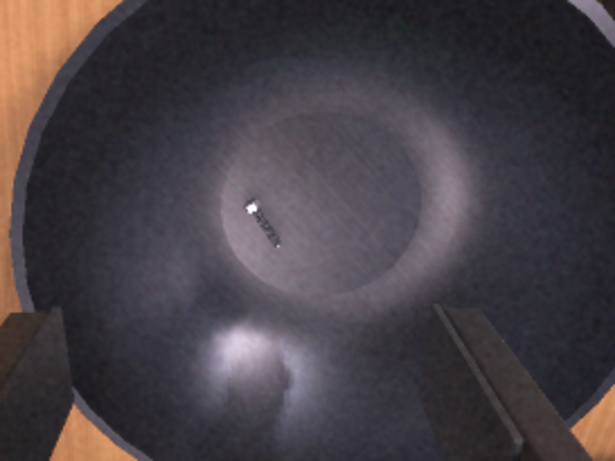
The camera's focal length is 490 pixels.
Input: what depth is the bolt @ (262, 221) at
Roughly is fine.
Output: ~6 in.
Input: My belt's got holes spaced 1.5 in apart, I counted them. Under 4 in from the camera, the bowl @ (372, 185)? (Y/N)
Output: N.
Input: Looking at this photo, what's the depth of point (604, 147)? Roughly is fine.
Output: ~5 in.
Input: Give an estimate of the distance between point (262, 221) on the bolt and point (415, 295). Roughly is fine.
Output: ~2 in.
